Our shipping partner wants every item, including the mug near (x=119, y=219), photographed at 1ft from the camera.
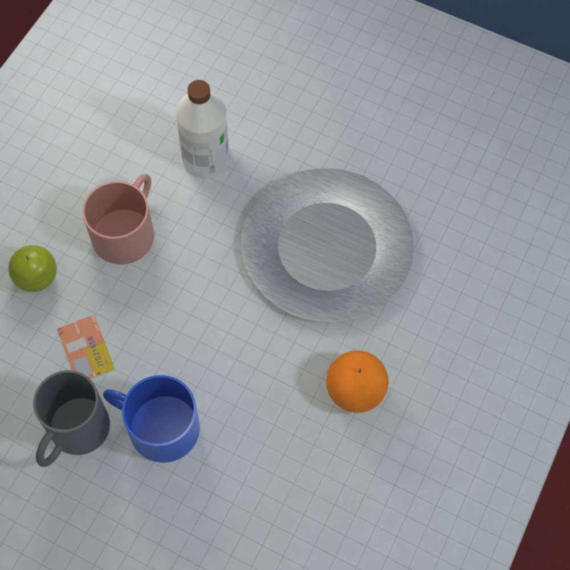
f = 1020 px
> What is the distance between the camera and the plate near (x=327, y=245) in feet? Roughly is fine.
Around 5ft
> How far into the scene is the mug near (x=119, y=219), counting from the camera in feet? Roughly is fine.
Around 5ft
